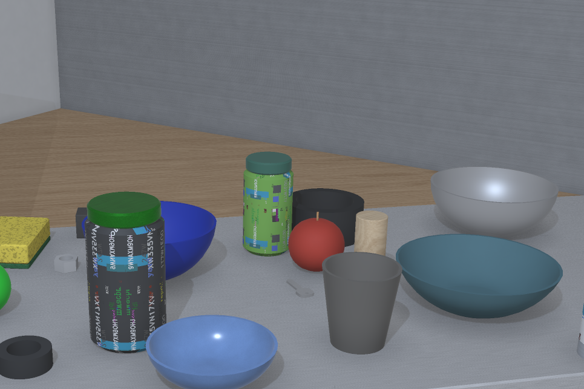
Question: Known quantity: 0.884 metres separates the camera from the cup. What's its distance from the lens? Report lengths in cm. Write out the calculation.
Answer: Distance ~ 88.4 cm (your figure)
No estimate is needed, so the answer is 88.4 cm.
